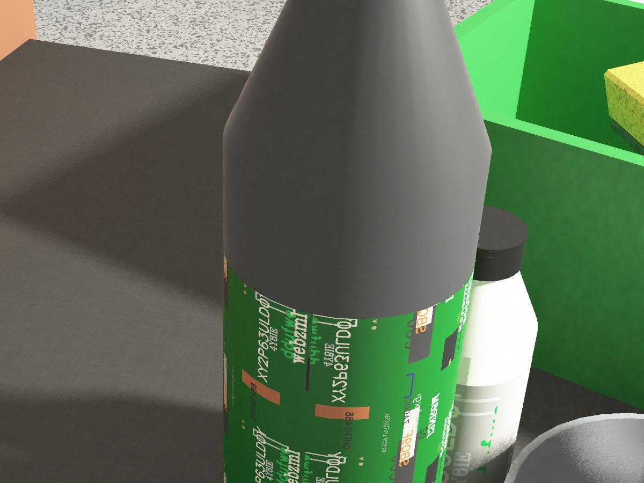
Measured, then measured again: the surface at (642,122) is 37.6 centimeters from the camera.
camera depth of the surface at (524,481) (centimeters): 30.5
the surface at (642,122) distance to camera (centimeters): 37.6
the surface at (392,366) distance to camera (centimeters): 23
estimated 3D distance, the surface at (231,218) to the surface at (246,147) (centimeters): 1.9
